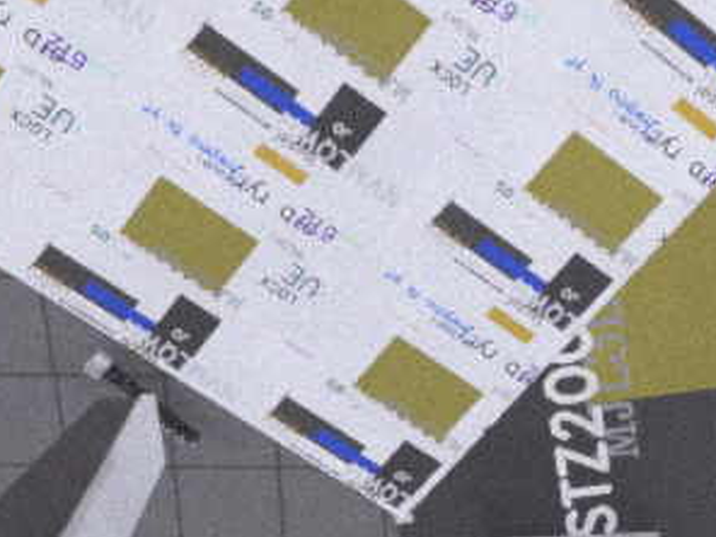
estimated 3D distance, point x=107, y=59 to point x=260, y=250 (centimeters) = 6
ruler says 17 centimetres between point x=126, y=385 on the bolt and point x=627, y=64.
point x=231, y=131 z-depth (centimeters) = 27
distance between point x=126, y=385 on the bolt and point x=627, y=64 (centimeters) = 17
